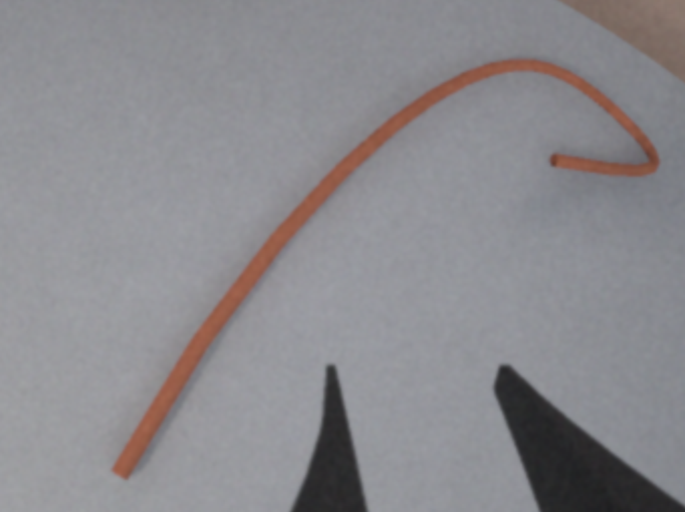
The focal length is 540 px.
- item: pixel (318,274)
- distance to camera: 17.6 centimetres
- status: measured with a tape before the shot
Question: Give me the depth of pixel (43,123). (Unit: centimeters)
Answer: 17.2 centimetres

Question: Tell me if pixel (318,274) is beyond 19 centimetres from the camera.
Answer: No

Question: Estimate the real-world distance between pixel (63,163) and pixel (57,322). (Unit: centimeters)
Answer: 5.7 centimetres

